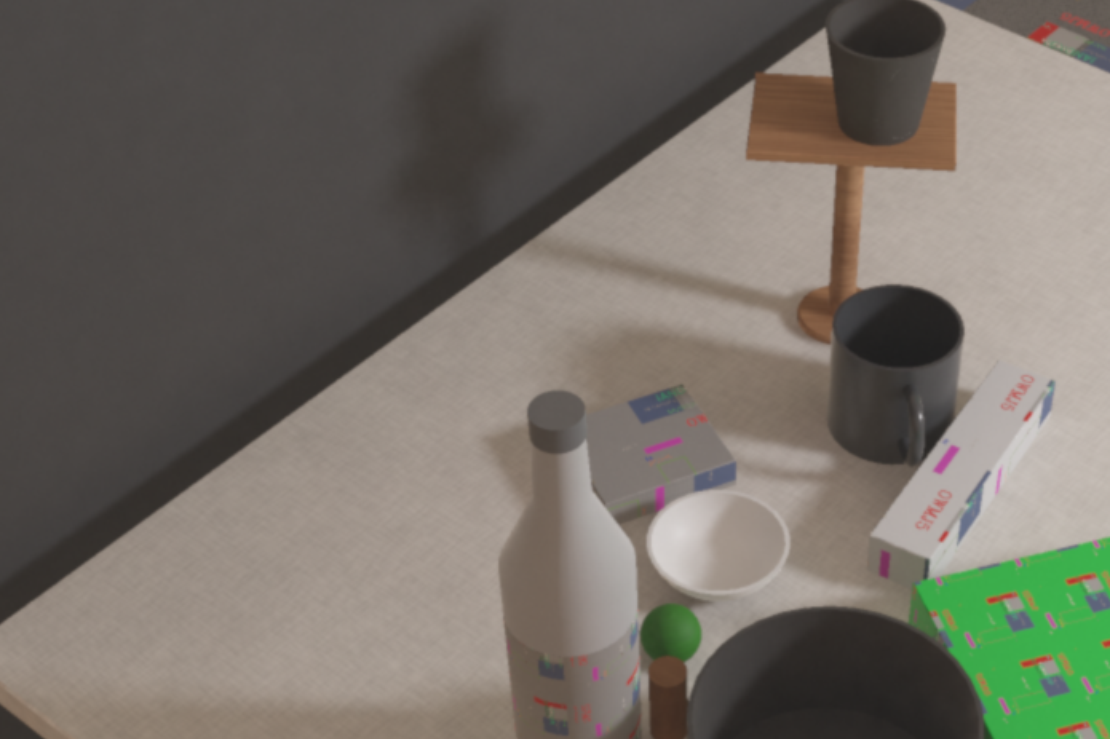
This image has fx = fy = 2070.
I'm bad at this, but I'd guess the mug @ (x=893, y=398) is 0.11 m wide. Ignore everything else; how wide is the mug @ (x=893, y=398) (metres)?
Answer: I'd say 0.09 m.
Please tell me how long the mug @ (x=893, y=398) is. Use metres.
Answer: Approximately 0.13 m.
